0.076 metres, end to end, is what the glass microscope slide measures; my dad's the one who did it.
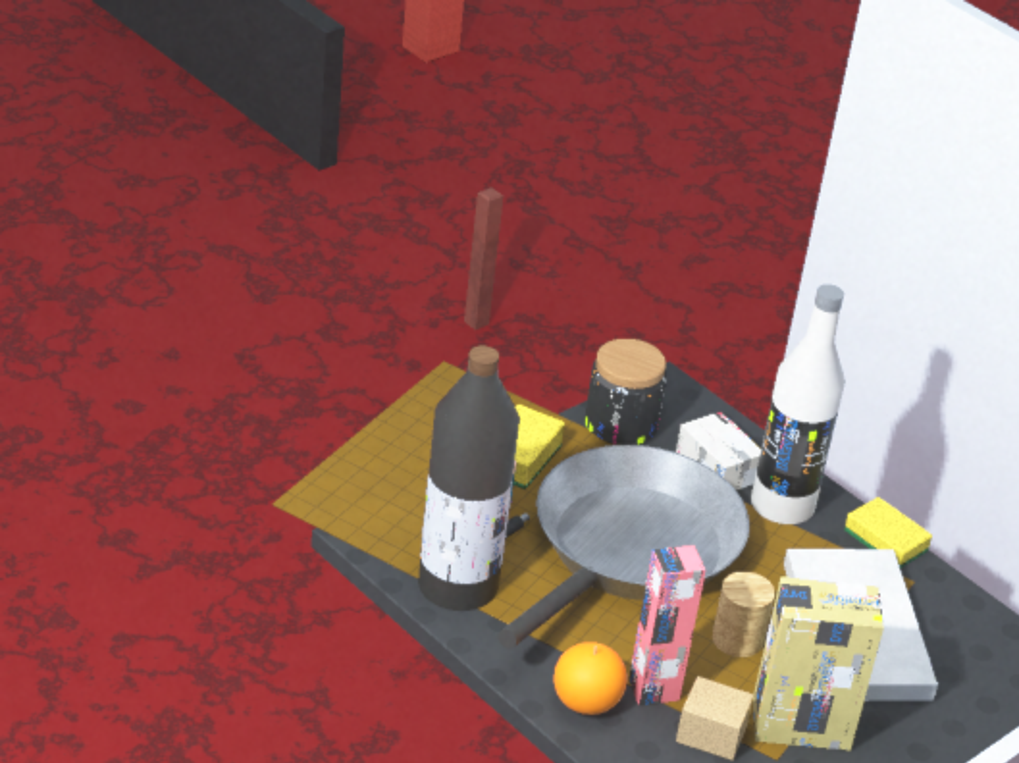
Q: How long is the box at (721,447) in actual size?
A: Around 0.1 metres.
